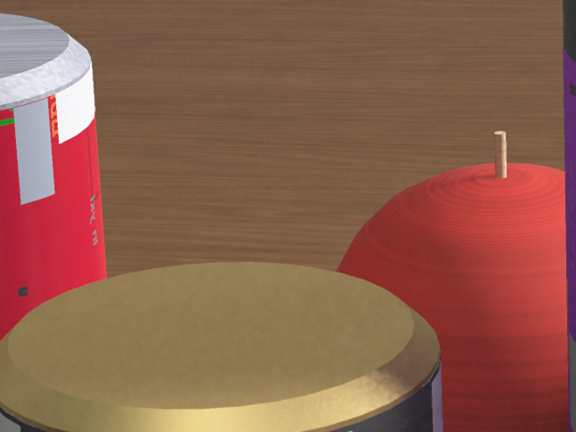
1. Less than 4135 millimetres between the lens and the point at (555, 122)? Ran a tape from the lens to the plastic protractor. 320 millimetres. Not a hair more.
Yes.
